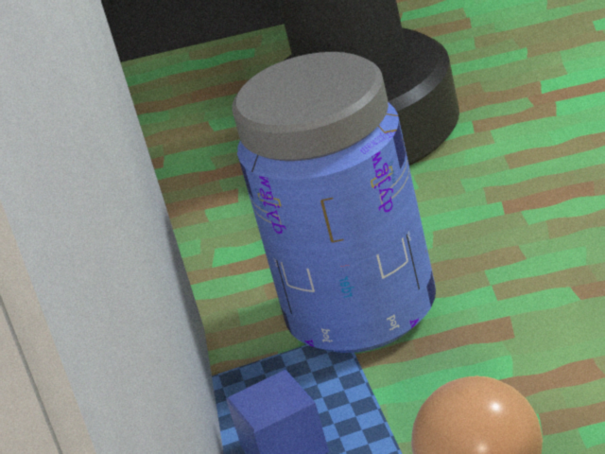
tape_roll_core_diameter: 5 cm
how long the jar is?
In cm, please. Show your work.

Distance ≈ 62.8 cm
Edges: (298, 57), (371, 349)
Apparent span = √((371 − 298)² + (349 − 57)²) = 301 px
Focal length ≈ 1680 px
True span = distance × apparent span / focal length = 62.8 × 301 / 1680 = 11.3 cm
